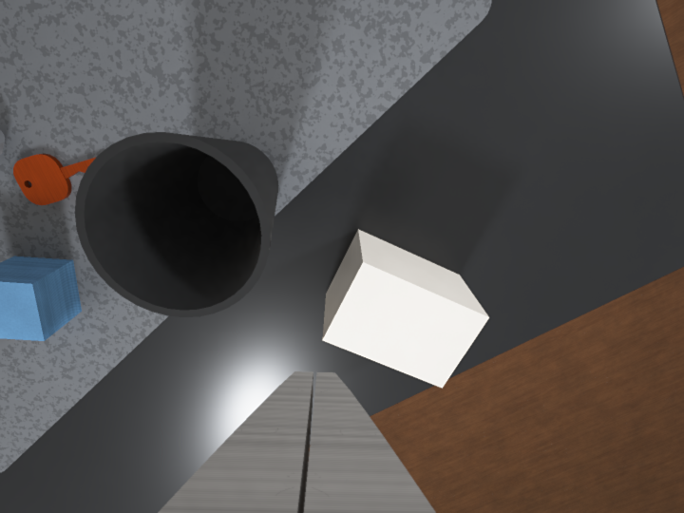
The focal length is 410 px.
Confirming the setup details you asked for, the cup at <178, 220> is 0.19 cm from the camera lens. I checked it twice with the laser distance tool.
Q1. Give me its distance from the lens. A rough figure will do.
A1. 0.19 cm can't be right. It looks like about 0.19 meters.

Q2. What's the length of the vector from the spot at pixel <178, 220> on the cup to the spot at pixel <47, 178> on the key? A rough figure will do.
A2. Approximately 0.09 meters.

